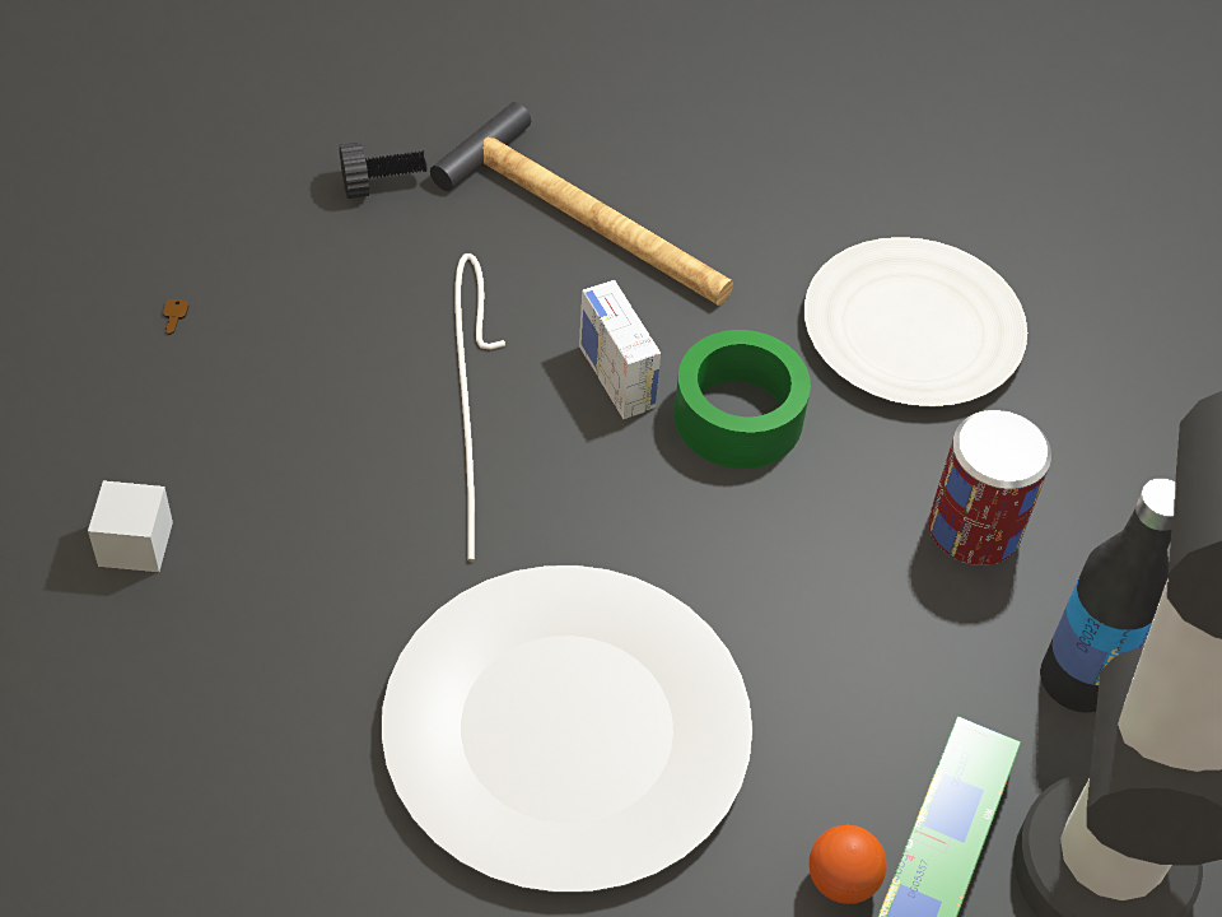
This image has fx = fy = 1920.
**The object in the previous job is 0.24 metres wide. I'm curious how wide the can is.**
0.07 metres

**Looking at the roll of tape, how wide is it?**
0.1 metres

